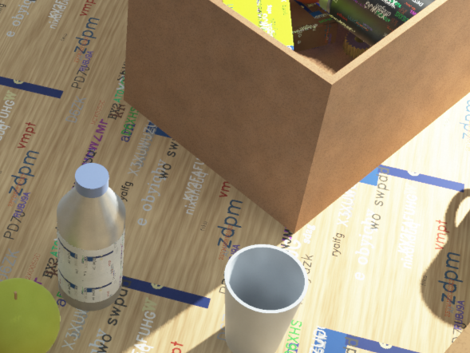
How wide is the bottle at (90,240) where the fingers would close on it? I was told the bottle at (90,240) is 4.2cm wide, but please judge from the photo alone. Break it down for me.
Distance from the camera ≈ 101.7 cm
Edge pixels: (57, 237), (124, 237)
Size in the image = 124 - 57 = 67 px
Focal length ≈ 1100 px
Physical size = distance from the camera · size in the image / focal length = 101.7 · 67 / 1100 = 6.2 cm
